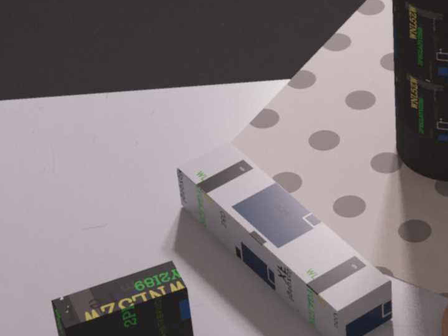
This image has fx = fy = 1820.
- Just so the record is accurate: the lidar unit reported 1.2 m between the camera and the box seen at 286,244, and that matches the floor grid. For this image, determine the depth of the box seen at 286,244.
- 1.2 m.
